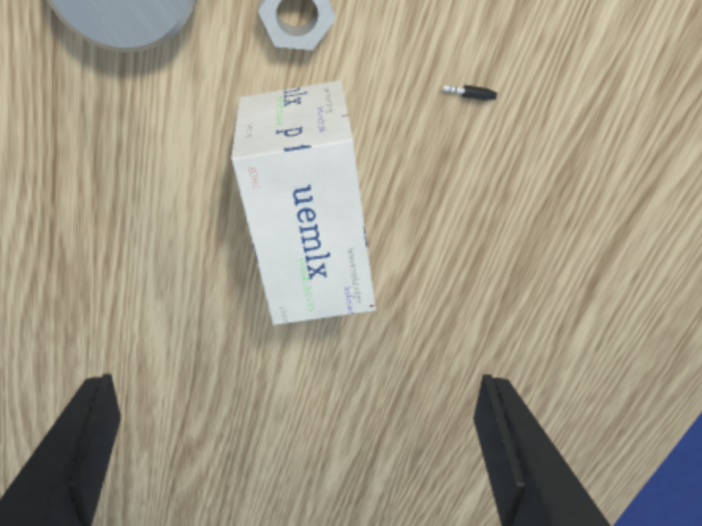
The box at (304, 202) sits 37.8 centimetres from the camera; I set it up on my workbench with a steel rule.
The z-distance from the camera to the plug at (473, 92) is 43.3 centimetres.
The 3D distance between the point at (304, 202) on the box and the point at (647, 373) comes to 38.6 centimetres.
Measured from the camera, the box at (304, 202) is 37.8 centimetres away.
